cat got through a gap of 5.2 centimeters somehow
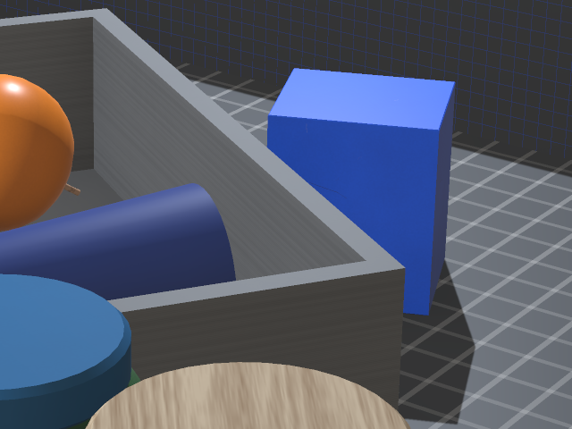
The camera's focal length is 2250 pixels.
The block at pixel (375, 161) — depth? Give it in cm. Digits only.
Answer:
86.9
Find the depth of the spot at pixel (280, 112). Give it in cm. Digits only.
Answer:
87.3
